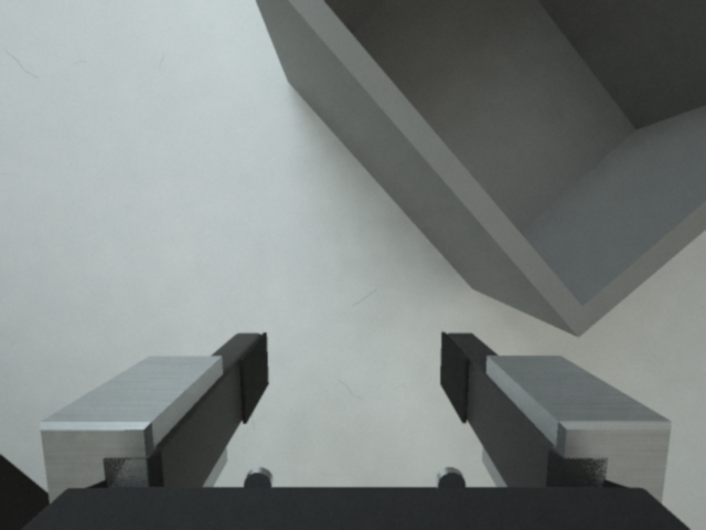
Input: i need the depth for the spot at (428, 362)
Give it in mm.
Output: About 193 millimeters from the camera.
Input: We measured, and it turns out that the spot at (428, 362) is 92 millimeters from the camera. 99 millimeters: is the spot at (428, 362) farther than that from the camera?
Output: No
